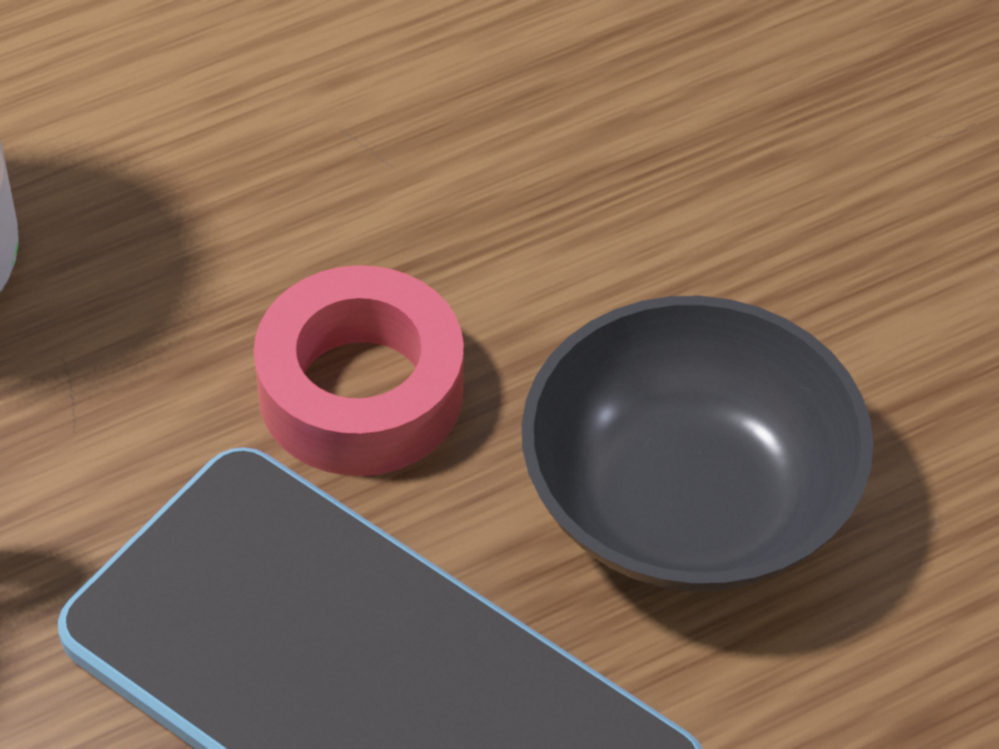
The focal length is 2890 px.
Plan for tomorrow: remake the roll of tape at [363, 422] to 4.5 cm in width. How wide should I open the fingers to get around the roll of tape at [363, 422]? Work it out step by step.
Depth ≈ 73.0 cm
Endpoints: (255, 370), (463, 370)
Size in pixels = 463 − 255 = 208 px
Physical size = depth × size in pixels / focal length = 73.0 × 208 / 2890 = 5.3 cm
